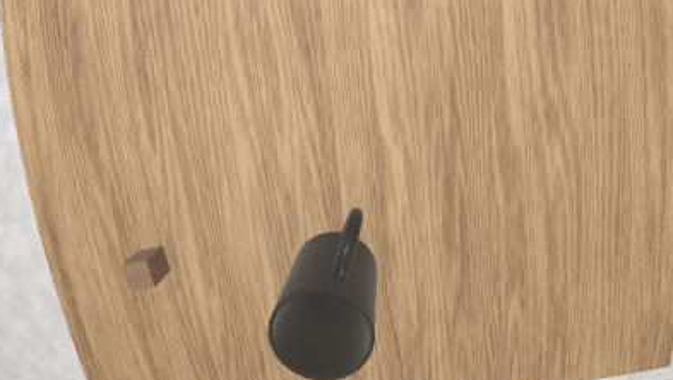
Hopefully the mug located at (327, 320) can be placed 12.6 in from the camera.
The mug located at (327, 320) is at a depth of 16.2 in.
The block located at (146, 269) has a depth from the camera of 16 in.
